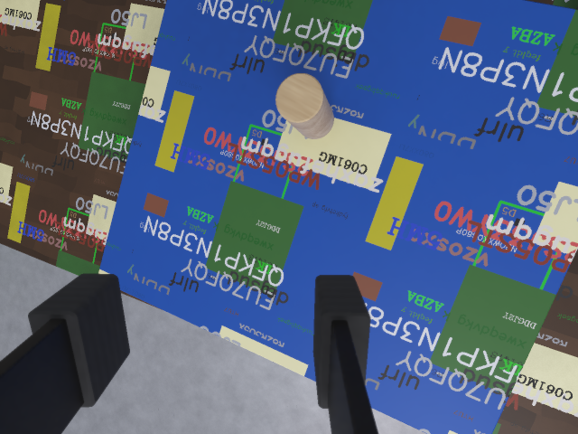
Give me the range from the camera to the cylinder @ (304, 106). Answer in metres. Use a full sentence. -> Seen from the camera, the cylinder @ (304, 106) lies at a depth of 0.141m.
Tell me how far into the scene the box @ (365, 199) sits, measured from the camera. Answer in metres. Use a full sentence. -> The depth at the box @ (365, 199) is 0.18m.
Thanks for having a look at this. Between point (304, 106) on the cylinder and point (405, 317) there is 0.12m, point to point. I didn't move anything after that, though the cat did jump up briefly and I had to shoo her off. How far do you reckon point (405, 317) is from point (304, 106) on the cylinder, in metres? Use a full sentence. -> The 3D distance between point (304, 106) on the cylinder and point (405, 317) comes to 0.12m.
